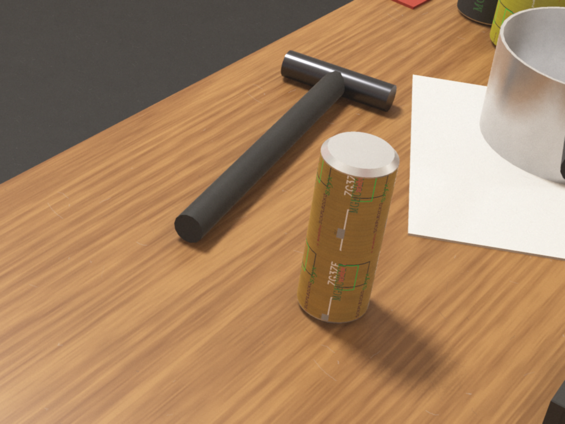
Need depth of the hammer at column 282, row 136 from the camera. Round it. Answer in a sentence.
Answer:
The camera is separated from the hammer at column 282, row 136 by 94 centimeters.
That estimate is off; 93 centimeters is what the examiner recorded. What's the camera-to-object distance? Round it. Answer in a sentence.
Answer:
The depth of the hammer at column 282, row 136 is 93 centimeters.
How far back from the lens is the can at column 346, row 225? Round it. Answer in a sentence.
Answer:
Along the camera's viewing axis, the can at column 346, row 225 is 72 centimeters out.
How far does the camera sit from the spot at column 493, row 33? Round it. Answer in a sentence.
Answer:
The spot at column 493, row 33 has a depth from the camera of 117 centimeters.
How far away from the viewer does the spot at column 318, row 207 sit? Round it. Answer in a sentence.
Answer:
The distance from the camera to the spot at column 318, row 207 is 73 centimeters.
